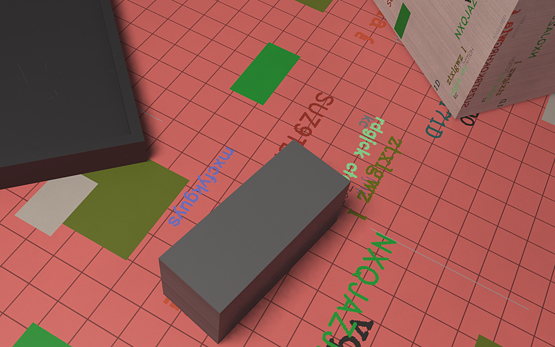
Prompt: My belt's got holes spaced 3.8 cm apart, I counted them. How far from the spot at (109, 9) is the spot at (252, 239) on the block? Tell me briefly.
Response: Somewhere around 13 cm.

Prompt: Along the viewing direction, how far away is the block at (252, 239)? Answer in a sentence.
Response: I'd say 18.3 cm.

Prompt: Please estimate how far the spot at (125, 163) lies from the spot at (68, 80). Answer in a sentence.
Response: I get 4.7 cm.

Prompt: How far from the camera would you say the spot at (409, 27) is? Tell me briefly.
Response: Roughly 26.8 cm from the viewpoint.

